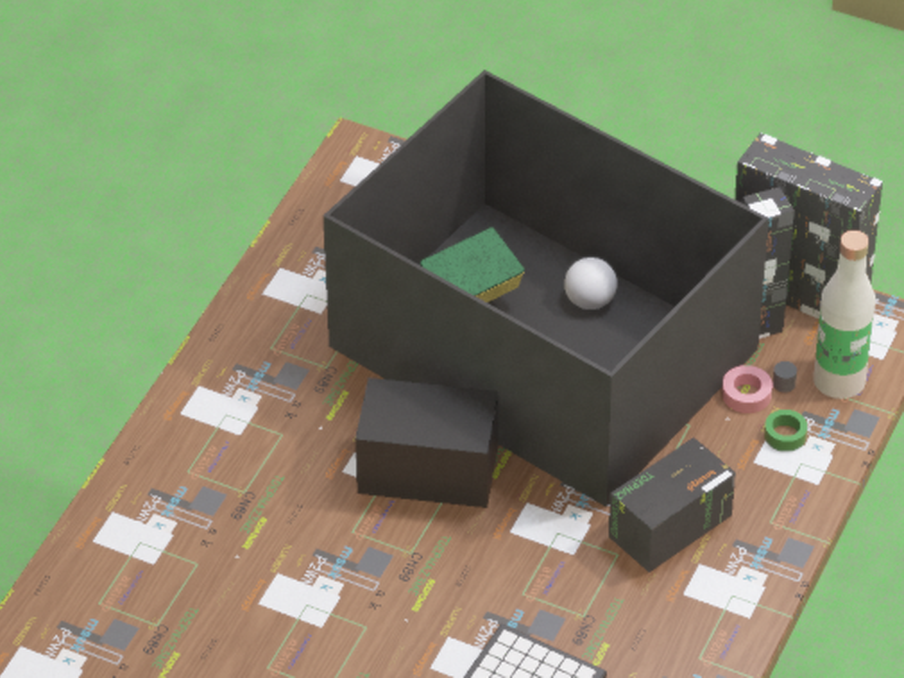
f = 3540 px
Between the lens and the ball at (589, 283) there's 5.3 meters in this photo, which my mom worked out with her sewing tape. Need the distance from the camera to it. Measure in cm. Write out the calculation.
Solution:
Depth ≈ 530.0 cm (your figure)
No estimate is needed, so the answer is 530.0 cm.
